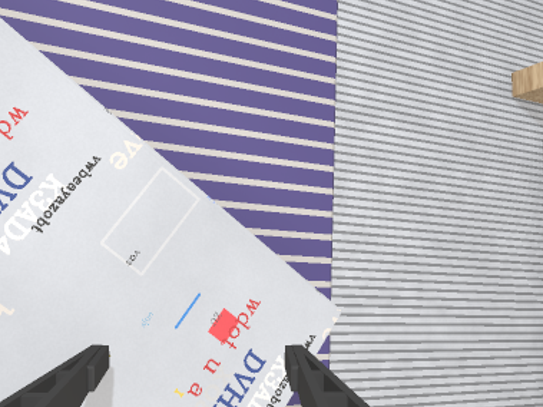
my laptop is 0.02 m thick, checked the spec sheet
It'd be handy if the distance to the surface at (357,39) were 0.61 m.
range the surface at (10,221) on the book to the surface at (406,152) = 1.21 m
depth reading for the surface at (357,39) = 1.26 m
